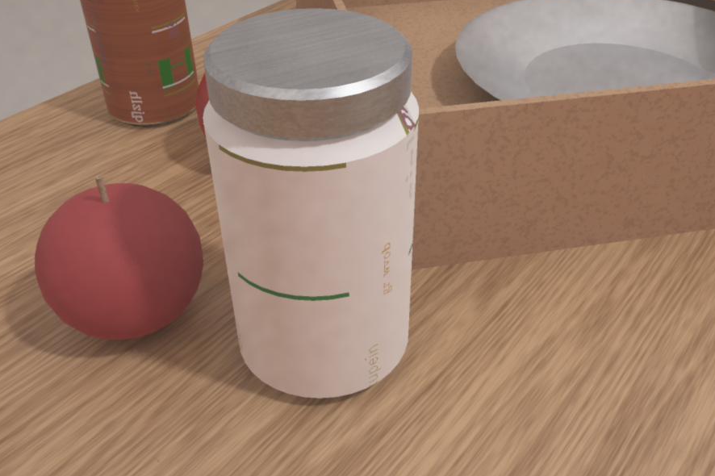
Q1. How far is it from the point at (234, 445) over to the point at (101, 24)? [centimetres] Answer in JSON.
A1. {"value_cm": 23.7}

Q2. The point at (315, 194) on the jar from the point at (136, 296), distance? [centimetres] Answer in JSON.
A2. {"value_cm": 9}

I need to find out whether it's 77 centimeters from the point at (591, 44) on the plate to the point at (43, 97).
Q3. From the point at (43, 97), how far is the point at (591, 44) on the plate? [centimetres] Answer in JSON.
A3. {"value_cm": 169.9}

